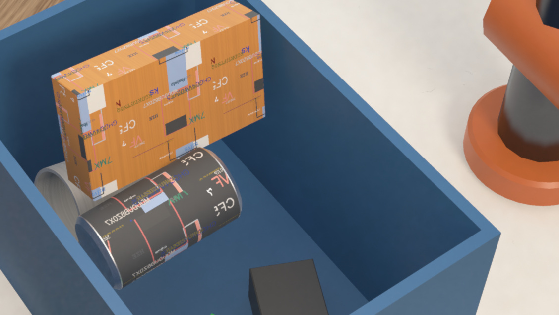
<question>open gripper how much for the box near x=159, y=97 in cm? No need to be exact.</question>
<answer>10 centimeters</answer>
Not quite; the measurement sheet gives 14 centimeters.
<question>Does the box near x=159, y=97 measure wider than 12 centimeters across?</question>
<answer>yes</answer>
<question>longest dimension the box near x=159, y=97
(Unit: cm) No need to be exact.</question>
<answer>24 centimeters</answer>
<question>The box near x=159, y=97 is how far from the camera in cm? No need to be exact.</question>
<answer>129 centimeters</answer>
